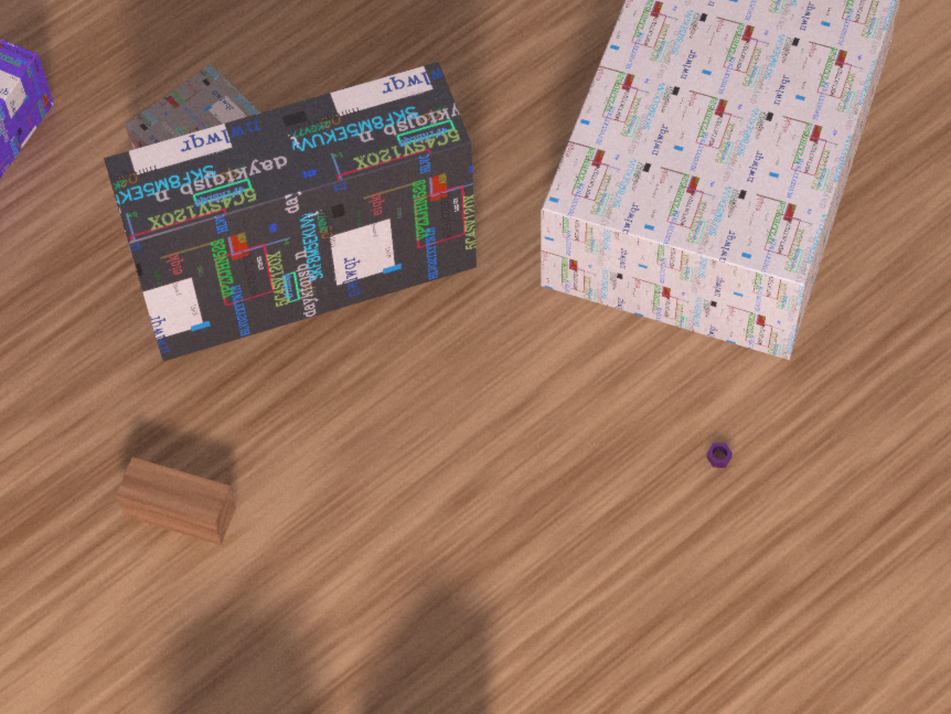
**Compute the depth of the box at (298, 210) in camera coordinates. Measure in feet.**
4.3

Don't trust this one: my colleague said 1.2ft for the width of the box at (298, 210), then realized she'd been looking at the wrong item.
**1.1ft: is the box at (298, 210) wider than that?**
No

